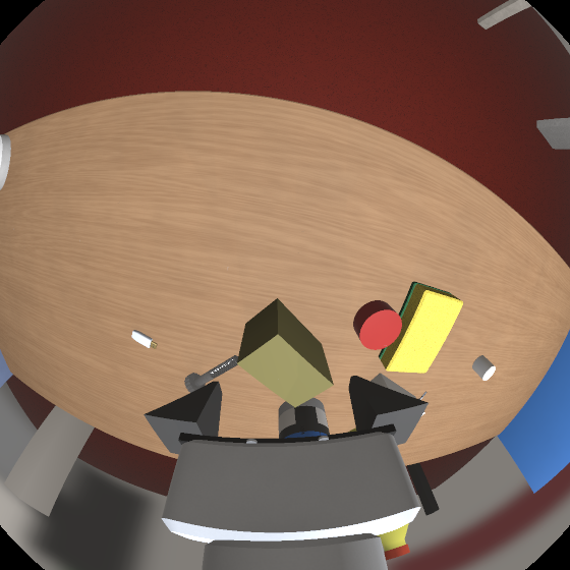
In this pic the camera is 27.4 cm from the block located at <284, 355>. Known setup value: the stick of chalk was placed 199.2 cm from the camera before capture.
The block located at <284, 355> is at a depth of 27.4 cm.
